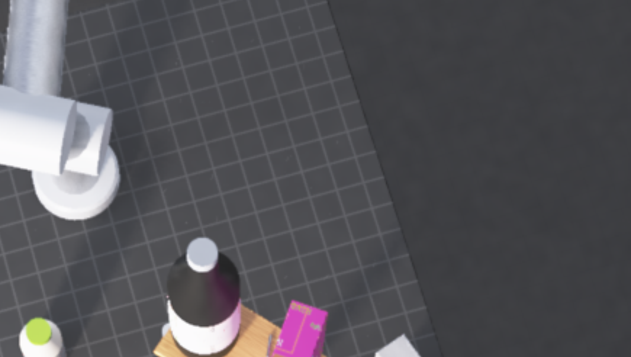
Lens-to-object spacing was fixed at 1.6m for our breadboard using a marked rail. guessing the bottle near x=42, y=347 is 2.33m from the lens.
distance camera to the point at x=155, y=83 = 3.13m
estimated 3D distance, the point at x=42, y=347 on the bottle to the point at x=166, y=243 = 0.24m
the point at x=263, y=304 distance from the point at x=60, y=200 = 0.28m
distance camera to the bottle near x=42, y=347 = 2.91m
